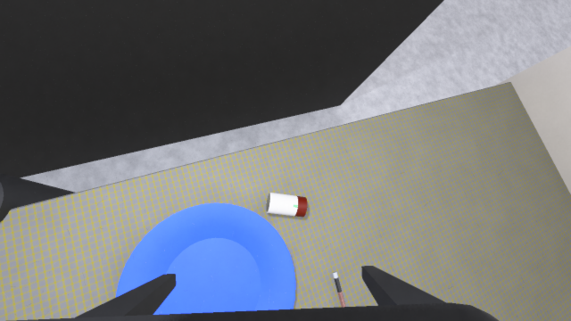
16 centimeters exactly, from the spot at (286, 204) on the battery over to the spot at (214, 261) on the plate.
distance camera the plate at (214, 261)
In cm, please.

44.4

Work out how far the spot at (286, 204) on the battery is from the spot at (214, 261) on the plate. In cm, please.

16

